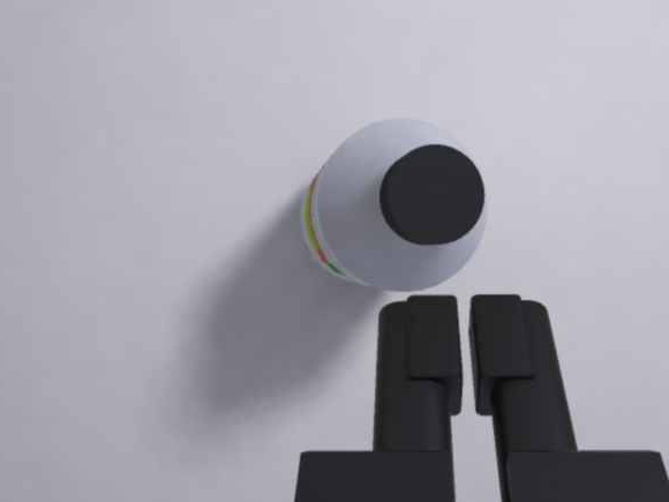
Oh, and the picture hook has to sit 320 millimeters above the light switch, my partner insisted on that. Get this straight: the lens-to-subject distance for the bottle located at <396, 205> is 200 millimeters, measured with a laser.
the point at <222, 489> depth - 333 millimeters.
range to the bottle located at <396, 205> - 200 millimeters.
